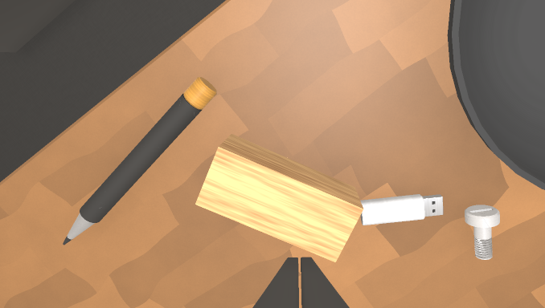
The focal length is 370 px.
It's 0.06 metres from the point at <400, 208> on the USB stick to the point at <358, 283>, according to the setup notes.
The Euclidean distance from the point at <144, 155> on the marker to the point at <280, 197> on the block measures 0.08 metres.
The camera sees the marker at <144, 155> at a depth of 0.21 metres.
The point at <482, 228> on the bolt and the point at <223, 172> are 0.15 metres apart.
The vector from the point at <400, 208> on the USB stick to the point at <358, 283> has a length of 0.06 metres.
